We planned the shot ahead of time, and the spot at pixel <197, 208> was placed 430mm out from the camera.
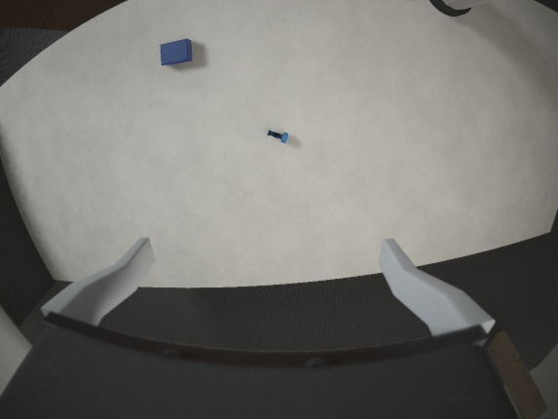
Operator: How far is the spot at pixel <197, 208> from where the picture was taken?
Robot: 430mm
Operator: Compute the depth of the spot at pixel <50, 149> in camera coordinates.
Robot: ~383mm
